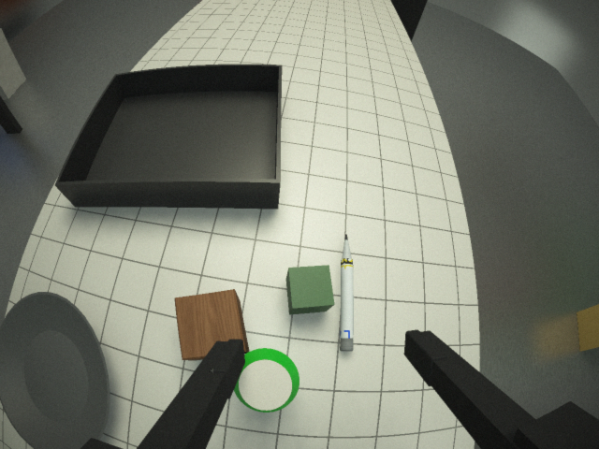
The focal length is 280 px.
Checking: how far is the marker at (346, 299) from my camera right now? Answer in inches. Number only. 10.6
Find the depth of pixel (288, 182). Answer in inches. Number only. 13.4
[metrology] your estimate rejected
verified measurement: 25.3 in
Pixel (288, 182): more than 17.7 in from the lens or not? Yes
